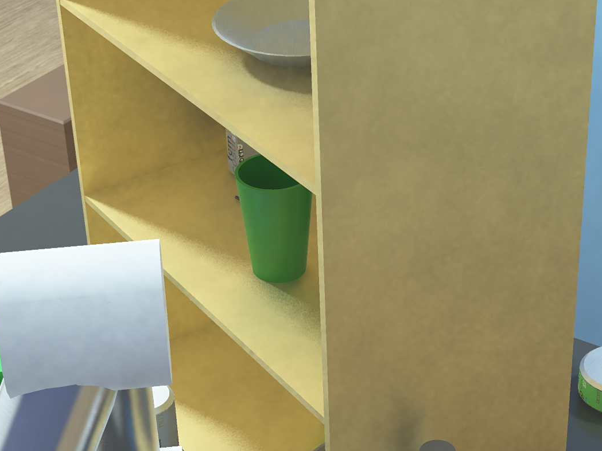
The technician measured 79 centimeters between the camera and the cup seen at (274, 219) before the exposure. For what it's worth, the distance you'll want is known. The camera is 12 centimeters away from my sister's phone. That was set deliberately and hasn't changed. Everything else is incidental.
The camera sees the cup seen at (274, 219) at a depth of 79 centimeters.
